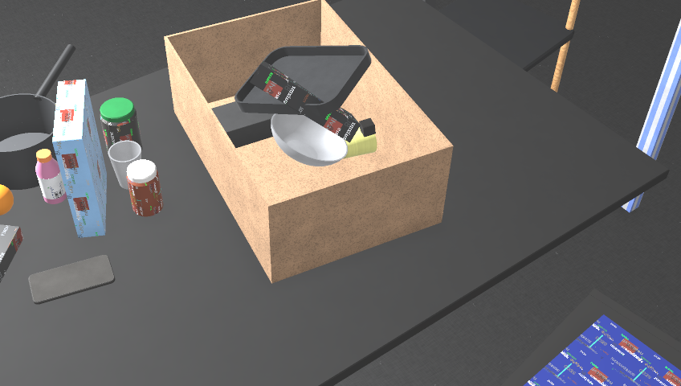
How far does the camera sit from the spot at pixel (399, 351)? About 268 centimetres from the camera.
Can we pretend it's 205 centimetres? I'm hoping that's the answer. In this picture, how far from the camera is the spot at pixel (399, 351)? The depth is 268 centimetres.
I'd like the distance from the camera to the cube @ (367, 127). 195 centimetres, roughly.
